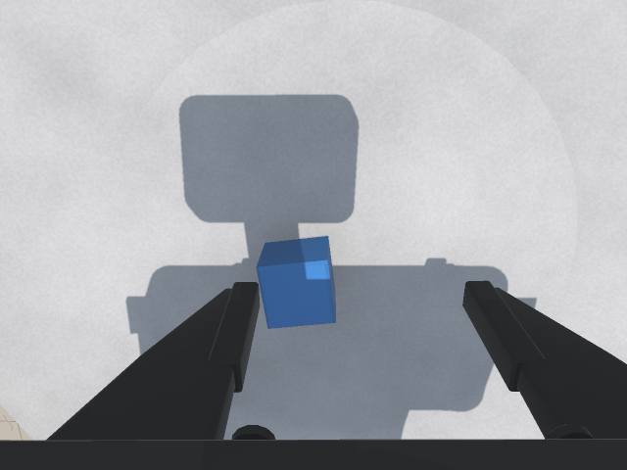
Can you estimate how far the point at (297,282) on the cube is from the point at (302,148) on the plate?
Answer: 36 mm
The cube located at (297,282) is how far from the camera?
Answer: 119 mm
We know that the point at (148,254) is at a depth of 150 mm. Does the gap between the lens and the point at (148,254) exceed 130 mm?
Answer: yes
